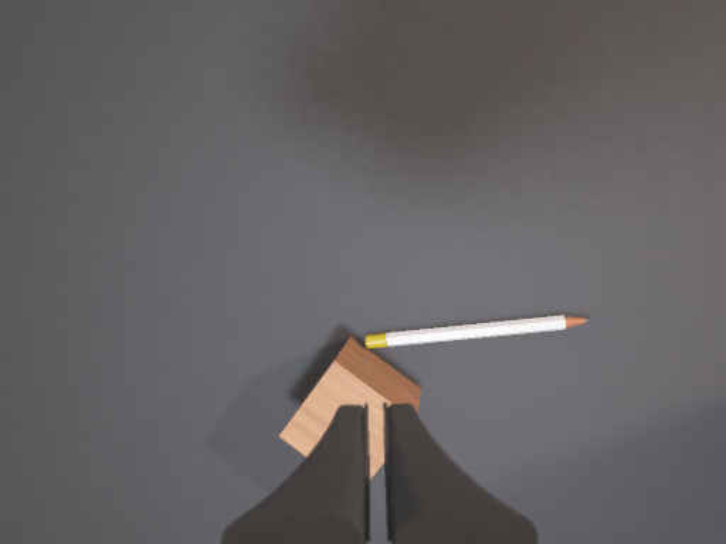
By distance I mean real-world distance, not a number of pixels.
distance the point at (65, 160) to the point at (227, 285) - 14 centimetres
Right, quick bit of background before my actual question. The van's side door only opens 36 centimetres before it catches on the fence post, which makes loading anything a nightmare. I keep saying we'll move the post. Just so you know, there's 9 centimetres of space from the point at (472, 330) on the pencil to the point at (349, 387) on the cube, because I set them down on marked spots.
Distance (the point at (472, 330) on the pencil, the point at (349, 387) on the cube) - 9 centimetres
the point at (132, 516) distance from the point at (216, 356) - 14 centimetres
